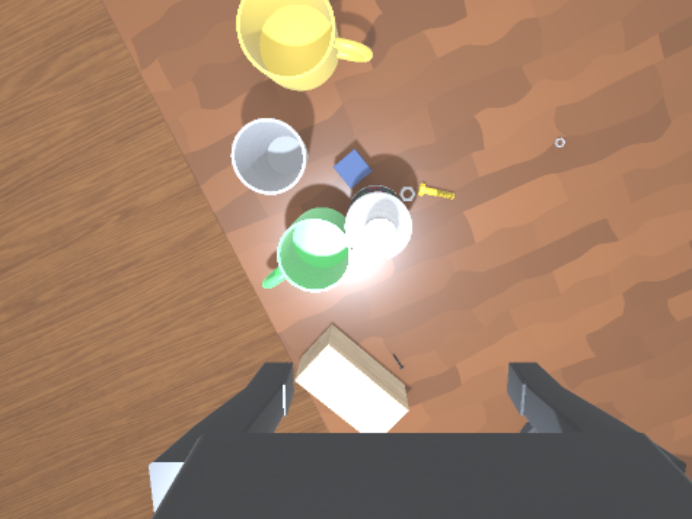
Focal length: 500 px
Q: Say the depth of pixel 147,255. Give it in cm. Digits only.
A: 148.3
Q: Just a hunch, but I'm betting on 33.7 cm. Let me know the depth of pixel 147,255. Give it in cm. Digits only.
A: 148.3
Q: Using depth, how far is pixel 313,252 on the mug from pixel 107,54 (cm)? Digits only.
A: 110.6
